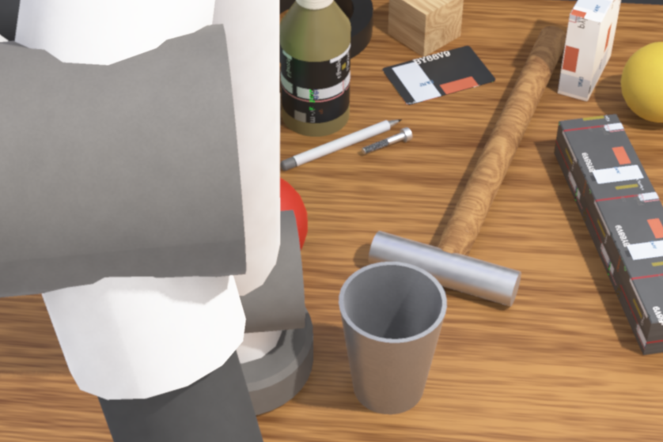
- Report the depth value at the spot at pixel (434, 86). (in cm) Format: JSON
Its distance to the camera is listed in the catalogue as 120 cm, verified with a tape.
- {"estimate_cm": 120}
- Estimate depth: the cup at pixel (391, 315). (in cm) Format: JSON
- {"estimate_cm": 95.5}
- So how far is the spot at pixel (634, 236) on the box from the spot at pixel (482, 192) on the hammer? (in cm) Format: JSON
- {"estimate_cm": 12.3}
